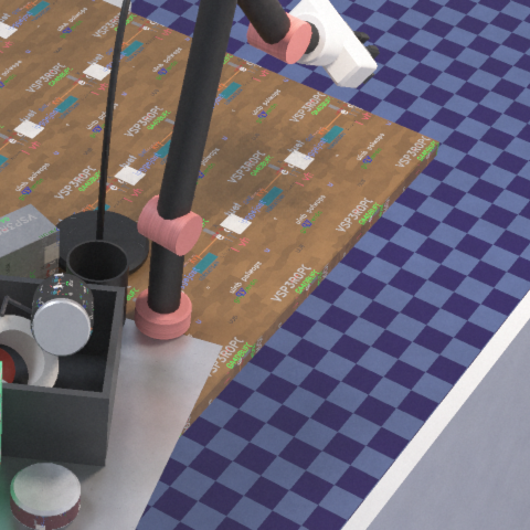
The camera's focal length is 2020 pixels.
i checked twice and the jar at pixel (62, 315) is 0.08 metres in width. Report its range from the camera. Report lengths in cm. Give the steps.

Actual span = 8.0 cm (your figure)
Endpoints: (32, 312), (92, 317)
Span in the image = √((92 - 32)² + (317 - 312)²) = 60 px
Depth = focal length × actual span / span in the image = 2020 × 8.0 / 60 = 269.3 cm
